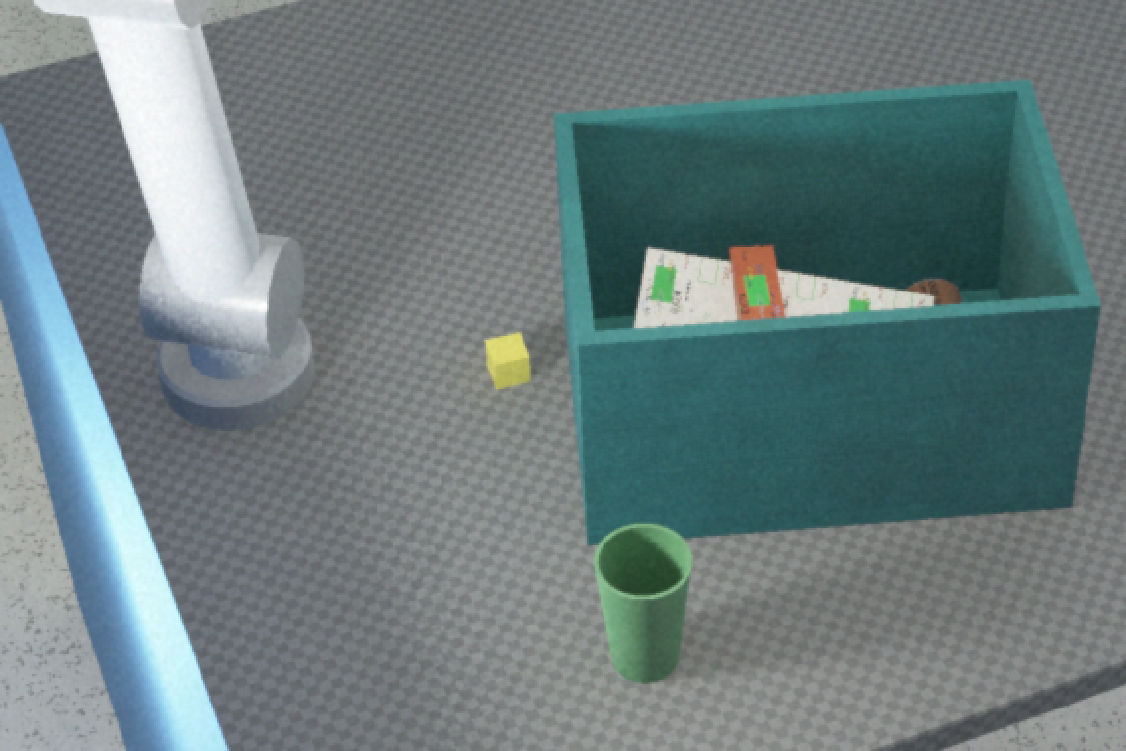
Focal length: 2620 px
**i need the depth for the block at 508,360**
roughly 2.14 m

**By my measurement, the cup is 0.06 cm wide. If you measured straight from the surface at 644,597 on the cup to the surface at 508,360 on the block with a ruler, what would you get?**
roughly 0.34 m

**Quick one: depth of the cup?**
roughly 1.85 m

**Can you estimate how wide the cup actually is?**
I think there's been a mix-up: it looks like 0.06 m, not 0.06 cm.

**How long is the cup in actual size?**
roughly 0.12 m

